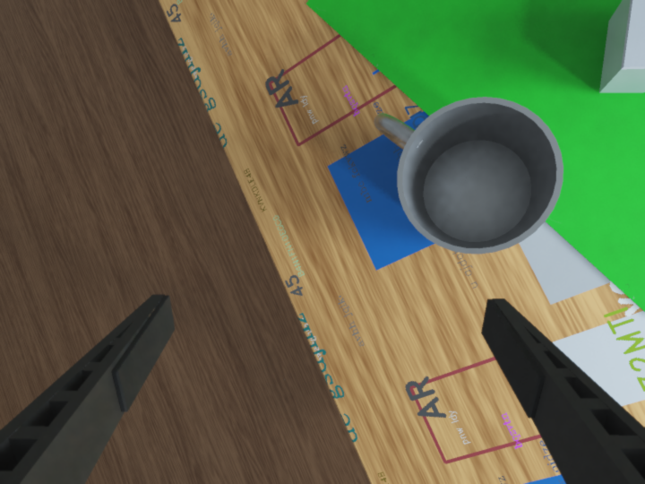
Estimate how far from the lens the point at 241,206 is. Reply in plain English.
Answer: Depth: 1.443 m.
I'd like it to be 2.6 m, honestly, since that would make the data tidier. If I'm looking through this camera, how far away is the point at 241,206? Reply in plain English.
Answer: Maybe 1.443 m.
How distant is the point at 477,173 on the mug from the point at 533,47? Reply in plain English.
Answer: I get 0.097 m.
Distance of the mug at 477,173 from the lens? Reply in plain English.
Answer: That's 0.316 m.
